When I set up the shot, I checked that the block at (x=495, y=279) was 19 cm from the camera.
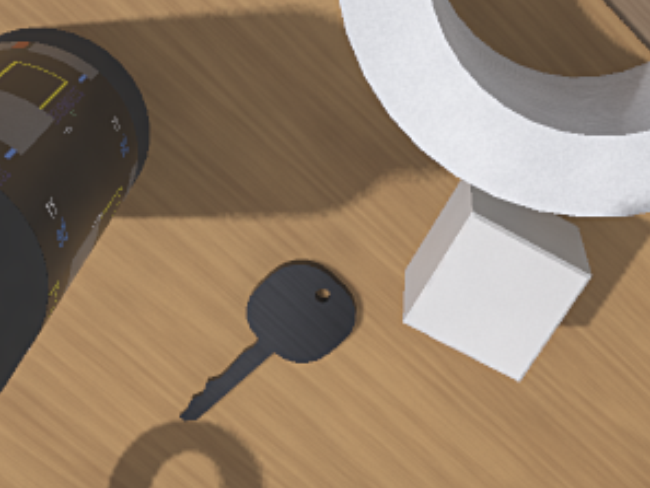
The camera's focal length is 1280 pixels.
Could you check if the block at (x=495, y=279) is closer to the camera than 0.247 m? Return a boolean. true
